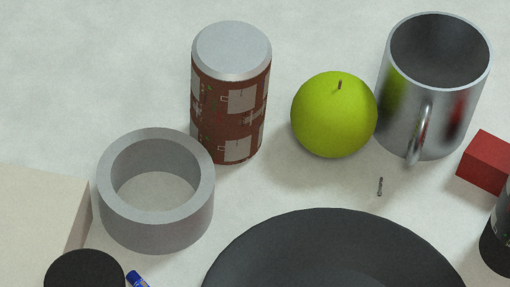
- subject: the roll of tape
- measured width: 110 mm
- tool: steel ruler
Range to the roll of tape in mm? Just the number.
1059
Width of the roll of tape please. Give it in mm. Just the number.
110
